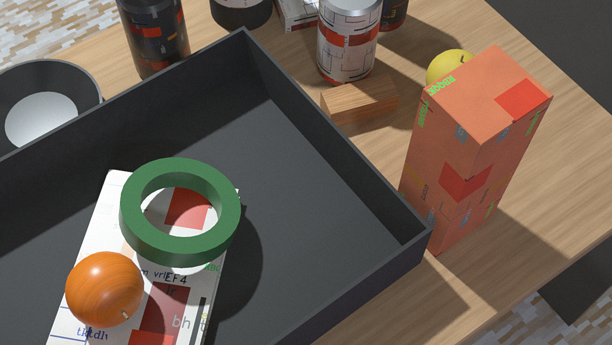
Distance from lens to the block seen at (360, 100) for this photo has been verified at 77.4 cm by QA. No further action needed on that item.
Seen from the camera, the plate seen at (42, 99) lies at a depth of 79.8 cm.
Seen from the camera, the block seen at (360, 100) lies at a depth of 77.4 cm.
